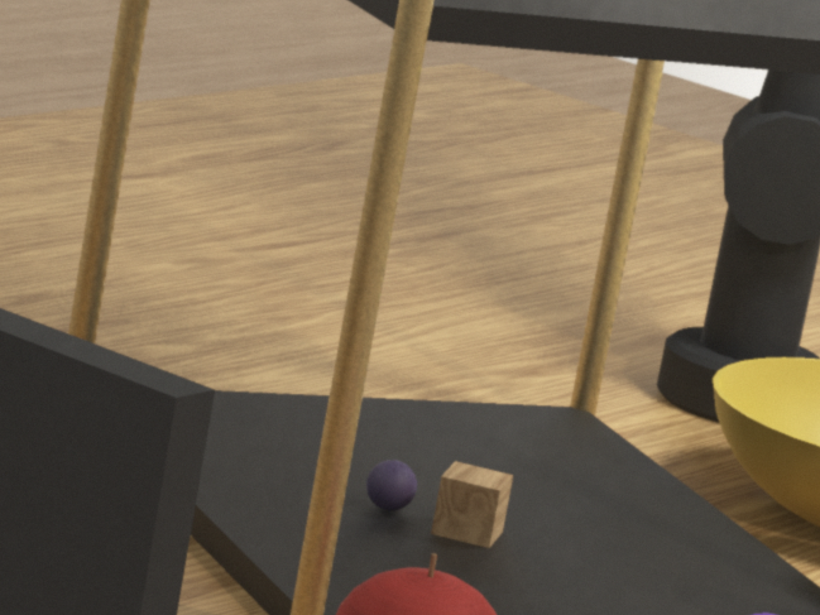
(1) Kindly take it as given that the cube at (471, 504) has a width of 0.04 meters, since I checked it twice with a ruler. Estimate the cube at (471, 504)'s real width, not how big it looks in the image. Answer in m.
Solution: That's given as 0.04 meters.
